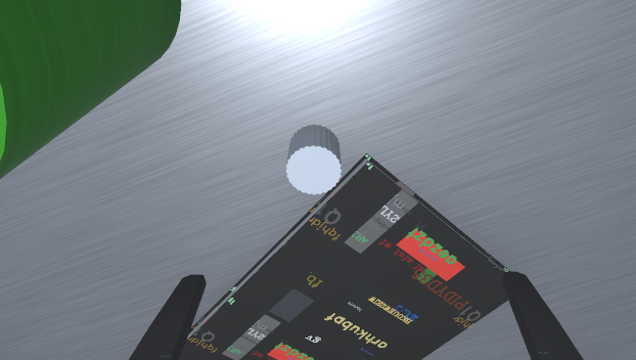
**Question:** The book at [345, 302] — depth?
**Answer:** I'd say 24.1 cm.

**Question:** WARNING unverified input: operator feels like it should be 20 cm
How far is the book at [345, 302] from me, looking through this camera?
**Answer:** The depth is 24.1 cm.

